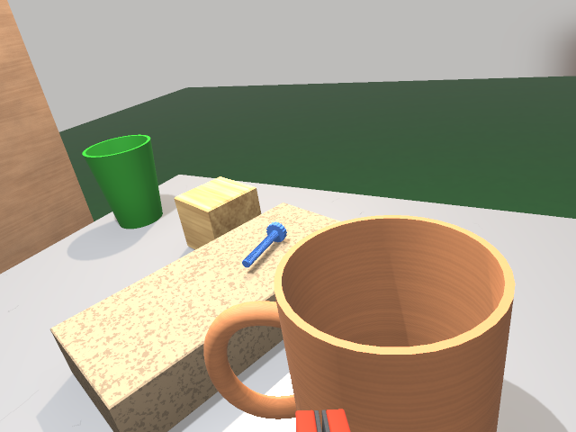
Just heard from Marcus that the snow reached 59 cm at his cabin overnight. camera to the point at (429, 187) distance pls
224.9 cm
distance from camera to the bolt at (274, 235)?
29.4 cm
